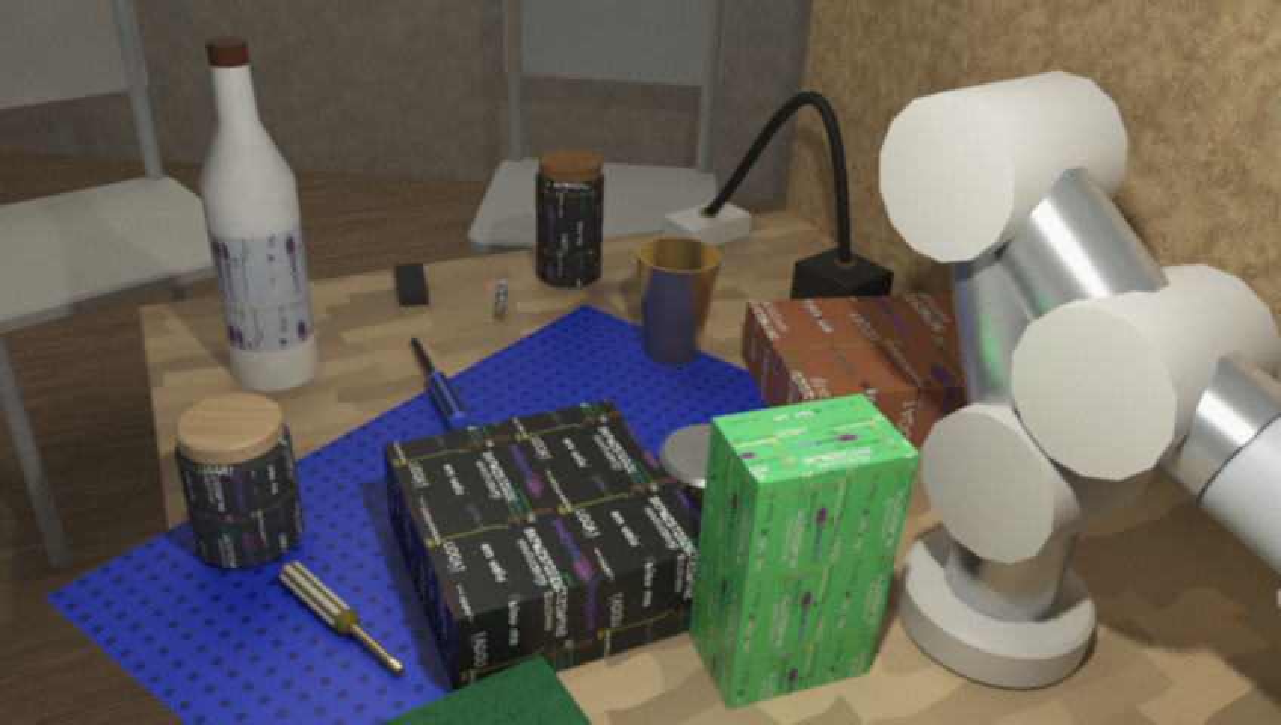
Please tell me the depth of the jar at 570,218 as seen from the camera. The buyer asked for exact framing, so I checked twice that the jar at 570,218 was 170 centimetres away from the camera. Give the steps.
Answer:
Depth = 170.0 cm (from the question)
No estimate is needed, so the answer is 170.0 cm.
